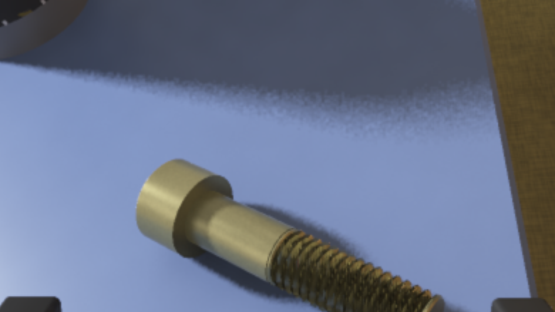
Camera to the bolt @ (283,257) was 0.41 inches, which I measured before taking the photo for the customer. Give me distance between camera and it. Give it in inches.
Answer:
0.41 inches can't be right. It looks like about 6.4 inches.
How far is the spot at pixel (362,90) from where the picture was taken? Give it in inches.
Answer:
8.5 inches from the camera.
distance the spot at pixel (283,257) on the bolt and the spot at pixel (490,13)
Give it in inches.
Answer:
Estimated: 54 inches.
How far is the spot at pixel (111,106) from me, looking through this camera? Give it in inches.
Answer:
That's 9.5 inches.
